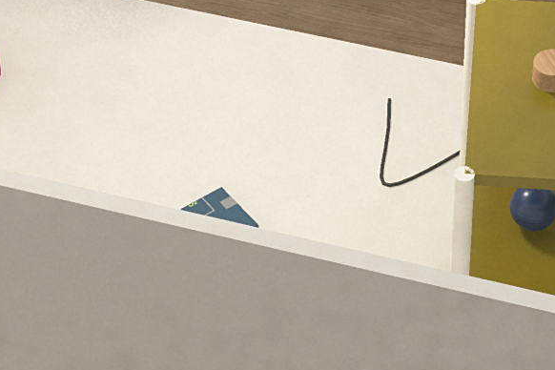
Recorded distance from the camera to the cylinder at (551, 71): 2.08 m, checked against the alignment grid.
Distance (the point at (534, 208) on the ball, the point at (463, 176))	0.17 m.
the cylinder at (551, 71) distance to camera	2.08 m.
